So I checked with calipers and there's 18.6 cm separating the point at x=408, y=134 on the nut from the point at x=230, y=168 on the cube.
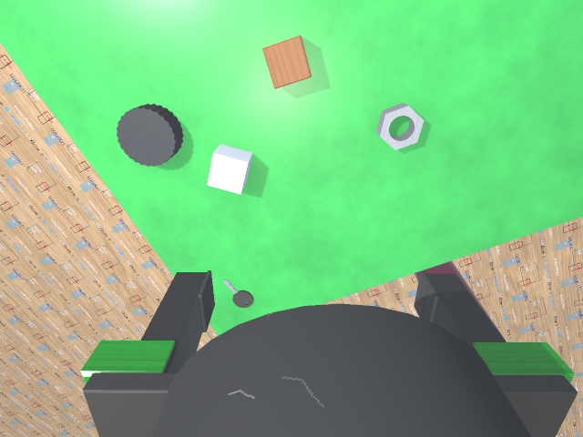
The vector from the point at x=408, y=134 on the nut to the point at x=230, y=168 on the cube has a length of 18.6 cm.
